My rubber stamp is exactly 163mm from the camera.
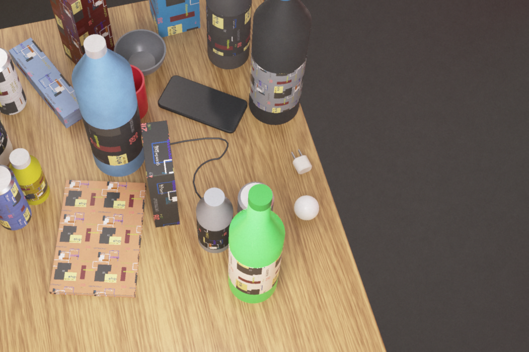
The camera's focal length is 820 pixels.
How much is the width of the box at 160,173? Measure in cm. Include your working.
Distance: about 116.2 cm
Edges: (146, 175), (174, 172)
Size in the image = sqrt((174 - 146)^2 + (175 - 172)^2) = 28 px
Actual size = distance * size in the image / focal length = 116.2 * 28 / 820 = 4.0 cm
